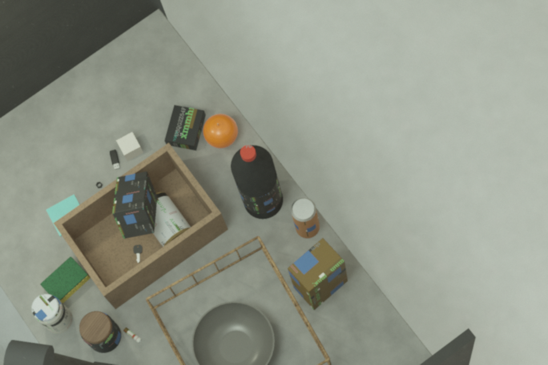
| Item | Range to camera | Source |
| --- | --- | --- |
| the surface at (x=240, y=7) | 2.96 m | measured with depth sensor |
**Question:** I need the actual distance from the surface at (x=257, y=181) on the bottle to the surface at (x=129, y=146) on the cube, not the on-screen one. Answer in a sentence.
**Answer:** The surface at (x=257, y=181) on the bottle and the surface at (x=129, y=146) on the cube are 0.31 m apart.

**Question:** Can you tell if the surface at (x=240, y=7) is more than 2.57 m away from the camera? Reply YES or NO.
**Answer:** YES.

